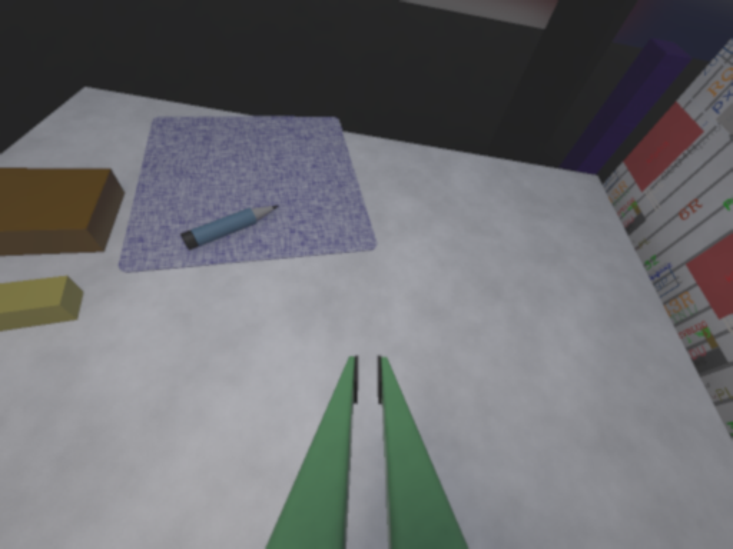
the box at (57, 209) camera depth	30.2 cm.
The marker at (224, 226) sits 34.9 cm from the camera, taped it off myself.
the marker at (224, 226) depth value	34.9 cm.
